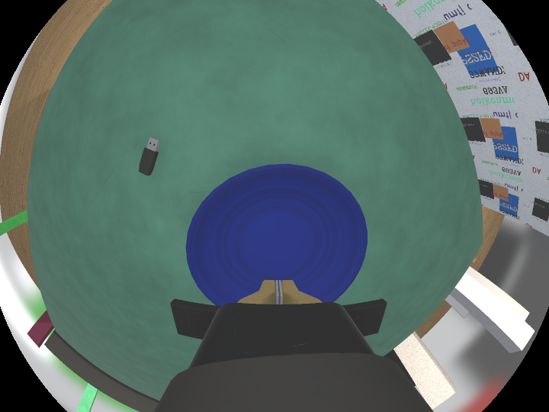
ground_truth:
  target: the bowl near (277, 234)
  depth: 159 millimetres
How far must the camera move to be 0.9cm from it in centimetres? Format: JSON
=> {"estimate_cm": 15}
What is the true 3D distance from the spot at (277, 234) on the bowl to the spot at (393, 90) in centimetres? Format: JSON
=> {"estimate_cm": 19.1}
